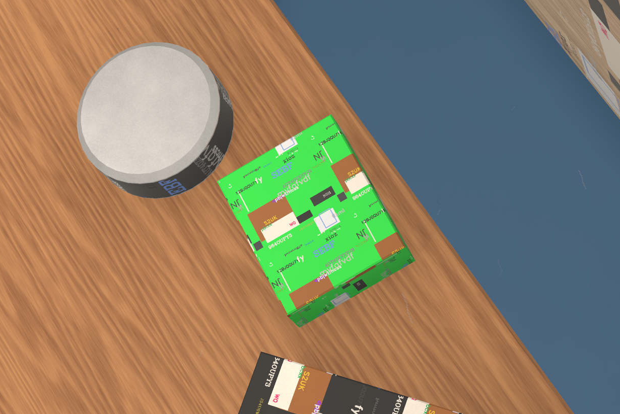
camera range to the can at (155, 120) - 108.1 cm
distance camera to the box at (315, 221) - 104.5 cm
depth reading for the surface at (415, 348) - 103.6 cm
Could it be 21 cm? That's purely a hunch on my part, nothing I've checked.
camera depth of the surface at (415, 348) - 103.6 cm
